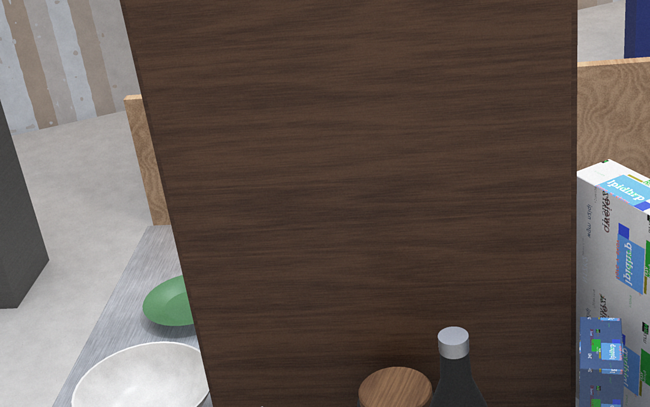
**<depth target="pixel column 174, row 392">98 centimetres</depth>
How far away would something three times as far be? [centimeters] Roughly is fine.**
294 centimetres

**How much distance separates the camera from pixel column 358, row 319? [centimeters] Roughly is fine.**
84 centimetres

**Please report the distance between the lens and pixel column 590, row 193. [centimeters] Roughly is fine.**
78 centimetres

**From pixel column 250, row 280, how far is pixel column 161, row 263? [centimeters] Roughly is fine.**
41 centimetres

